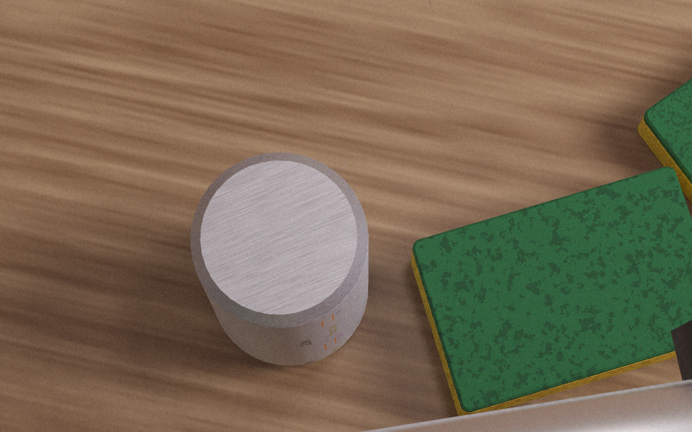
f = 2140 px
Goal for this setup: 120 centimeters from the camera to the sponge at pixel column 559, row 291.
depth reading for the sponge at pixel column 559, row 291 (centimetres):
87
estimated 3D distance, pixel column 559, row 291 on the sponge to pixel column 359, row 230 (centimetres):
11.7
